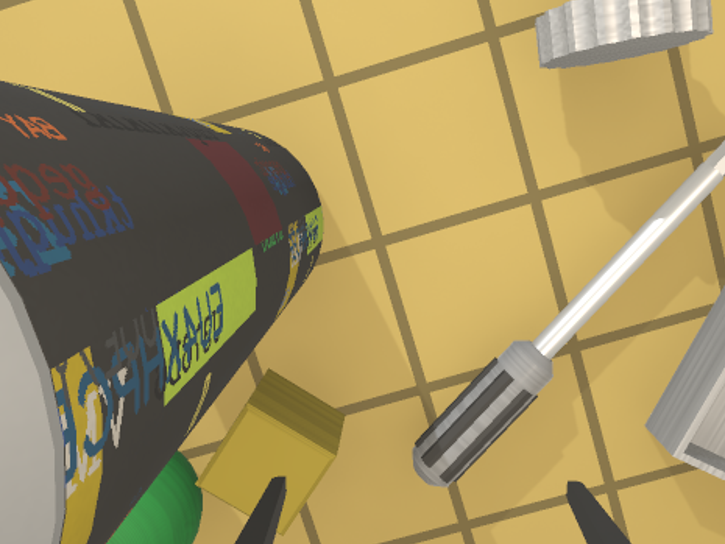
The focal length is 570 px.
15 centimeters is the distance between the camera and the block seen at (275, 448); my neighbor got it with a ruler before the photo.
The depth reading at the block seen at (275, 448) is 15 centimeters.
